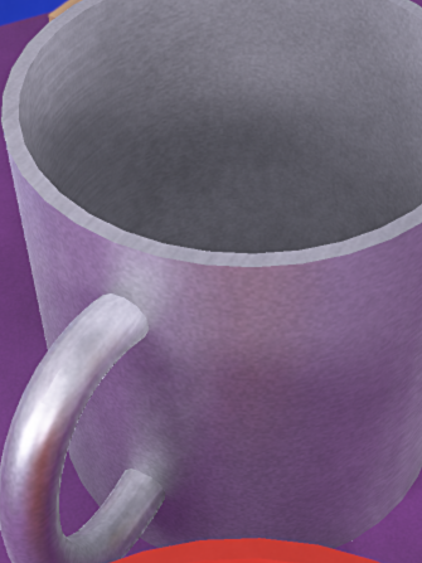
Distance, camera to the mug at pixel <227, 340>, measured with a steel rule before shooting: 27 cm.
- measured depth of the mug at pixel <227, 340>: 27 cm
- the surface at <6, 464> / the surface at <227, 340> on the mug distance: 5.7 cm
